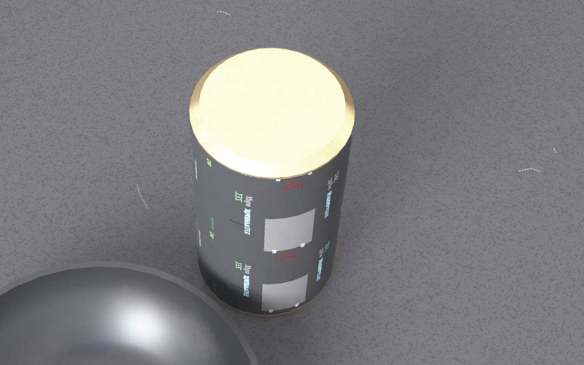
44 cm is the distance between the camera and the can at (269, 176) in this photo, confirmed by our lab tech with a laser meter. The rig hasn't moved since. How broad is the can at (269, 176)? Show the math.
Depth = 44.0 cm (as stated)
Opposite edges: (193, 185), (346, 177)
Span in the image = √((346 - 193)² + (185 - 177)²) = 153 px
Focal length ≈ 1070 px
Real span = depth × span in the image / focal length = 44.0 × 153 / 1070 = 6.3 cm
